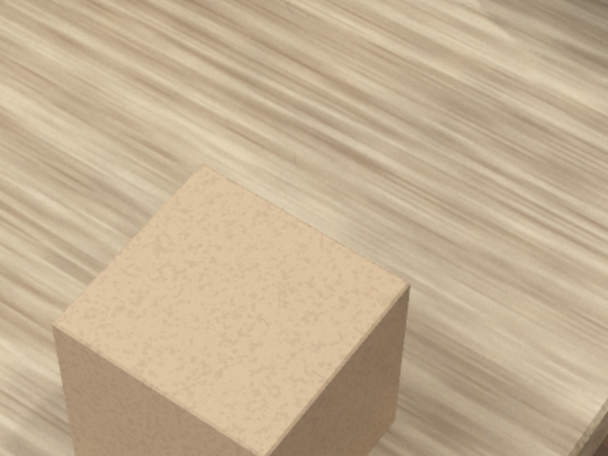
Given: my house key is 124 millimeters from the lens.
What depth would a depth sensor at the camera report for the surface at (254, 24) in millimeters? 670
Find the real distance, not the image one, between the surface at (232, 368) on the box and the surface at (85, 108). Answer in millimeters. 179
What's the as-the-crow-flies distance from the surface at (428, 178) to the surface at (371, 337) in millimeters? 134
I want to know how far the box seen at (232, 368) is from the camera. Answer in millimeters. 495
